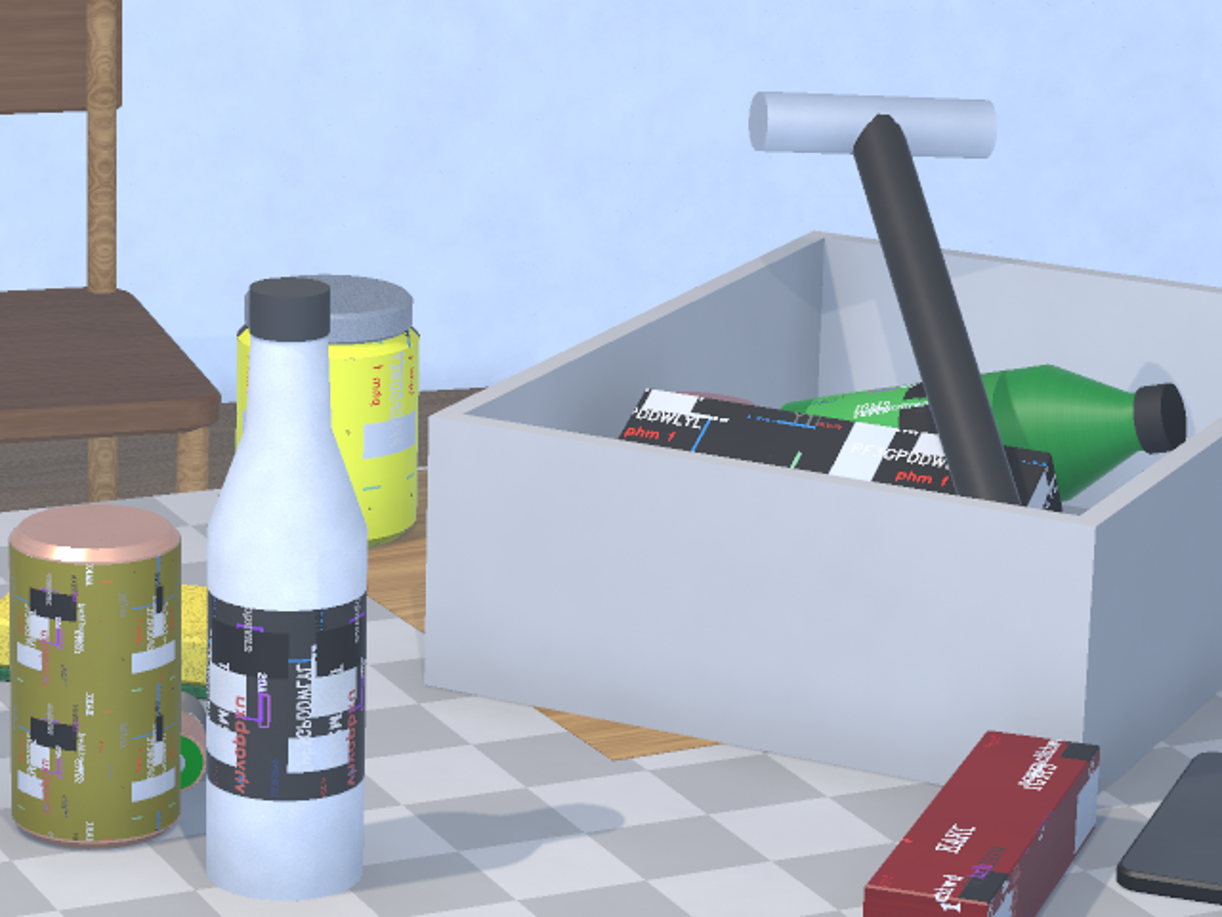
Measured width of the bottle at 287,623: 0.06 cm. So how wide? It looks closer to 0.06 m, so I'd double-check that 0.06 cm.
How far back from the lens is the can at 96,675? about 1.74 m
